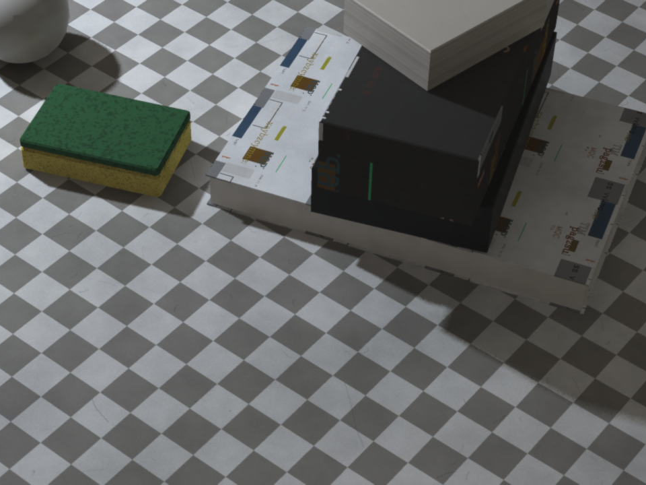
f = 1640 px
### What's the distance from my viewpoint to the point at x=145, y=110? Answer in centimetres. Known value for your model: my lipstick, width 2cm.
102cm

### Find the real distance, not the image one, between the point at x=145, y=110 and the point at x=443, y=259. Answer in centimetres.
21.4cm

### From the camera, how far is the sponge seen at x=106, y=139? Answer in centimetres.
100cm

